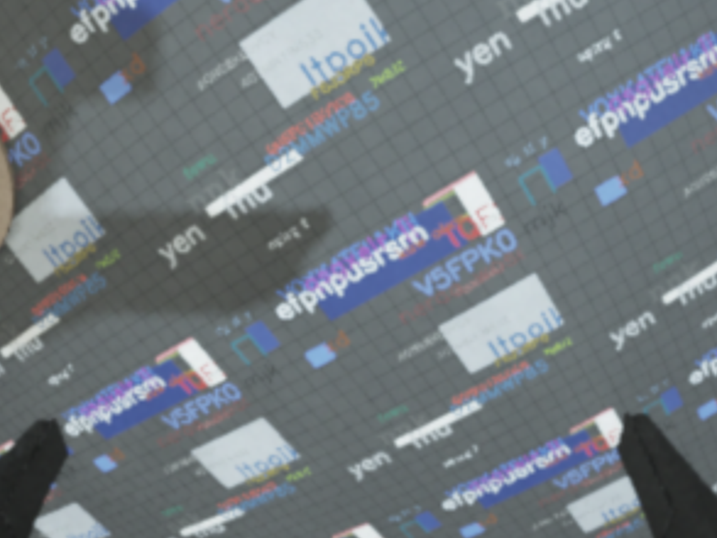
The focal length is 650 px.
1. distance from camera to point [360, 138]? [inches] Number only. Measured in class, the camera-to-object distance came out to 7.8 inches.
7.8
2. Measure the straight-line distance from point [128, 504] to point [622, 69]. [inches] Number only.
10.8
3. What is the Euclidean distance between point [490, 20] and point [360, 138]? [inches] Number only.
2.1
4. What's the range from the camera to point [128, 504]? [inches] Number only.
10.9
